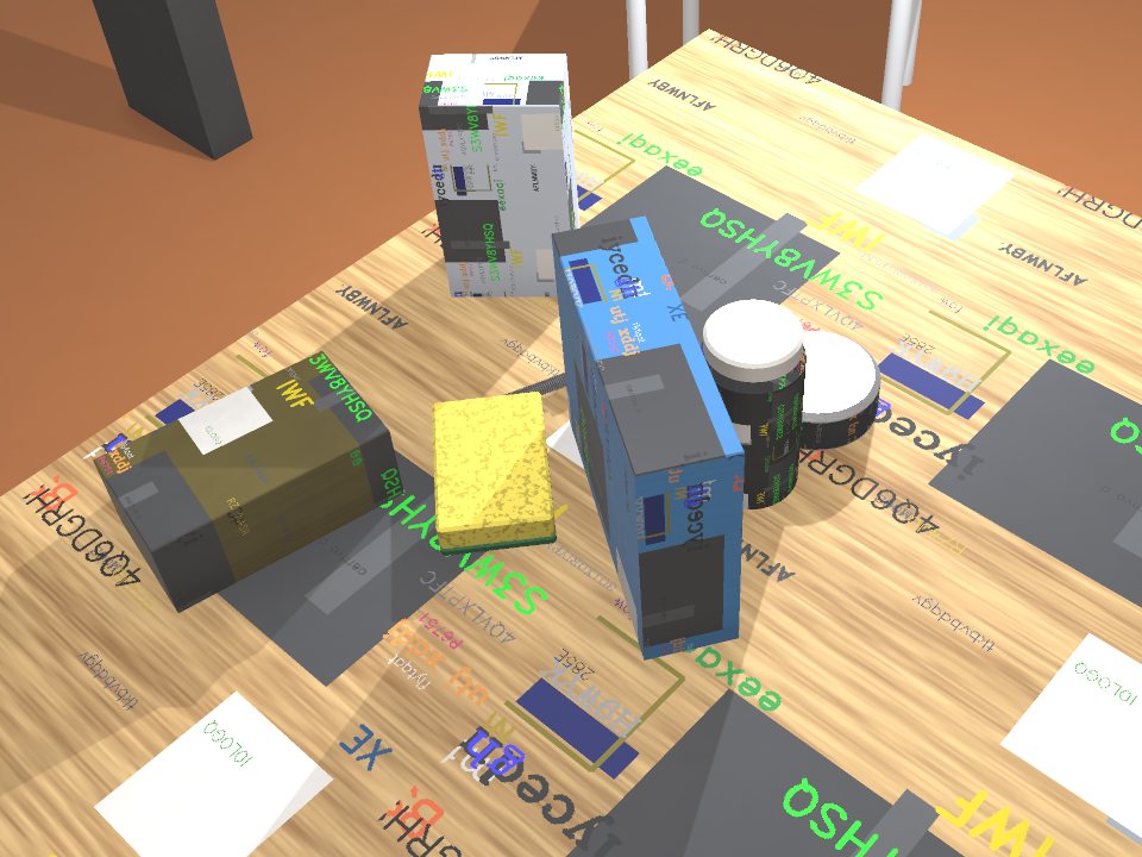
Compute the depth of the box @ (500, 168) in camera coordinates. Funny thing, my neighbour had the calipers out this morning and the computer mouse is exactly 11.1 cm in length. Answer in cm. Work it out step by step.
Physical size ≈ 17.5 cm
Opposite edges: (490, 54), (509, 296)
Size in the image = √((509 - 490)² + (296 - 54)²) = 243 px
Focal length ≈ 1420 px
Depth = focal length × physical size / size in the image = 1420 × 17.5 / 243 = 102.3 cm
